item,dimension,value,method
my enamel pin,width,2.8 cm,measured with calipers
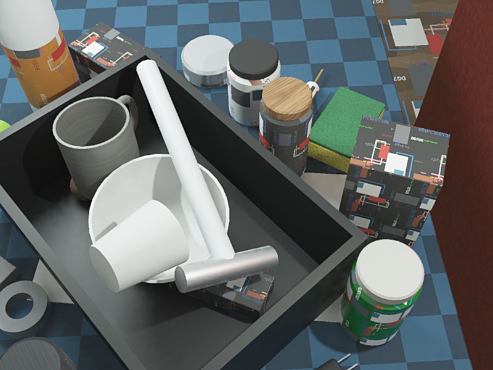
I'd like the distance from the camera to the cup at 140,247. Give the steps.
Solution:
Actual size ≈ 6.1 cm
Endpoints: (124, 220), (152, 276)
Apparent size = √((152 − 124)² + (276 − 220)²) = 63 px
Focal length ≈ 570 px
Distance = focal length × actual size / apparent size = 570 × 6.1 / 63 = 55.2 cm
